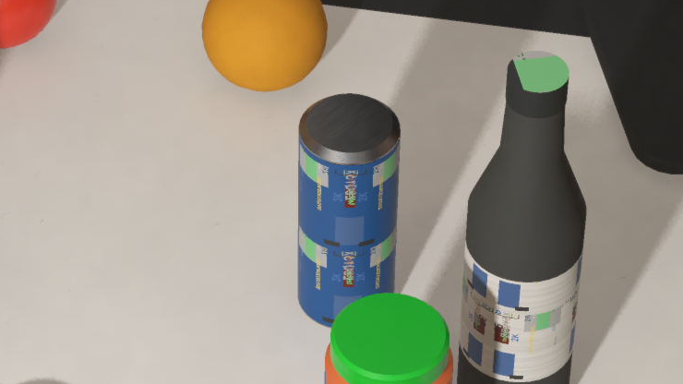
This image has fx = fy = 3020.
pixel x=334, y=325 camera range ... 1.48 metres
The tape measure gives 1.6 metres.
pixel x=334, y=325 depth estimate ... 1.6 metres
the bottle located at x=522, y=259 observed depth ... 1.63 metres
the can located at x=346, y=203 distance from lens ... 1.71 metres
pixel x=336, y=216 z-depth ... 1.72 metres
